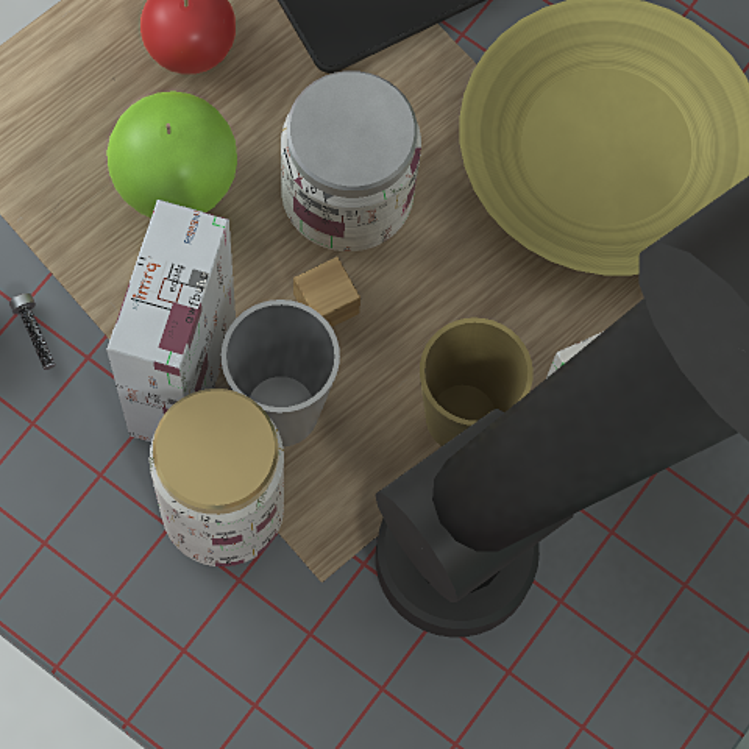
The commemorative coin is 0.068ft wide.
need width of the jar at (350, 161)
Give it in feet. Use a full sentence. The physical width of the jar at (350, 161) comes out to 0.3ft.
